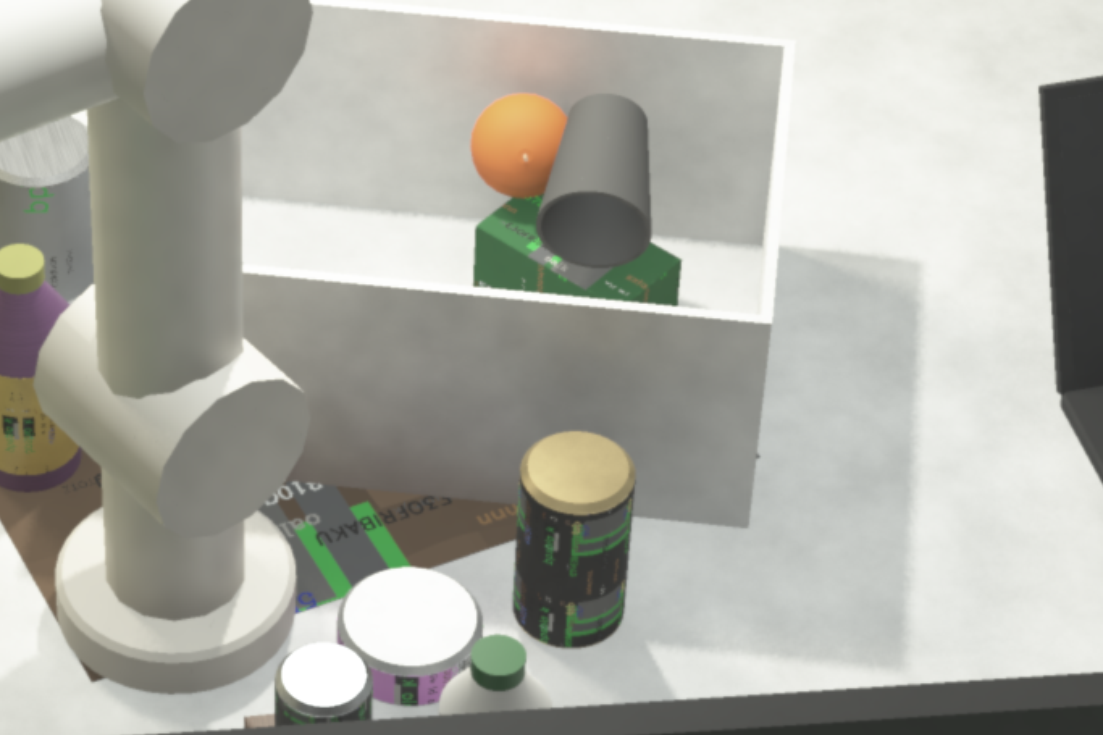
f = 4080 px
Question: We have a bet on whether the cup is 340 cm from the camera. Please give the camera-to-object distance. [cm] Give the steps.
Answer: True size ≈ 10.6 cm
Edge pixels: (594, 94), (594, 267)
Apparent size = 267 − 94 = 173 px
Distance from the camera = focal length × true size / apparent size = 4080 × 10.6 / 173 = 250.0 cm
